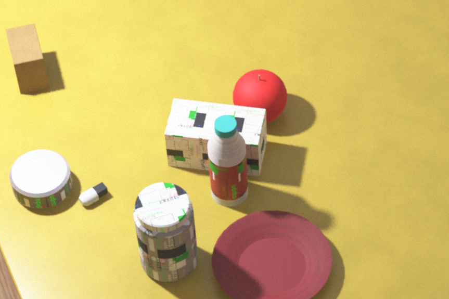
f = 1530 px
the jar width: 0.08 m
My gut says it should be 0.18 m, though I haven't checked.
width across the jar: 0.08 m
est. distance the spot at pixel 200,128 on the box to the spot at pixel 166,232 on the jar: 0.22 m
